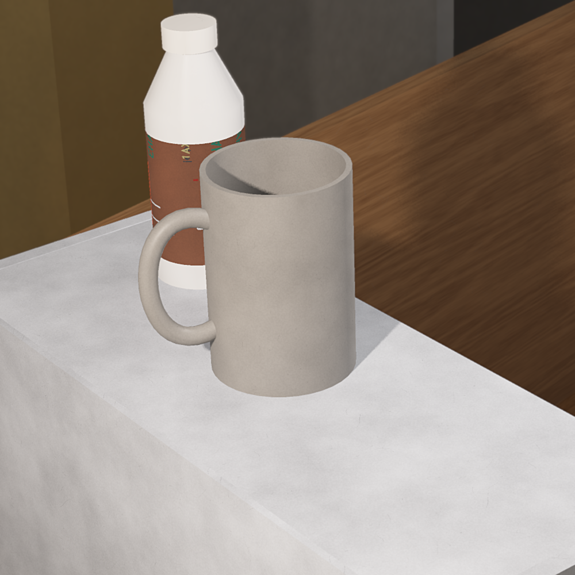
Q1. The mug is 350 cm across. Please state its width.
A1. I think there's been a mix-up: it looks like 10.8 cm, not 350 cm.

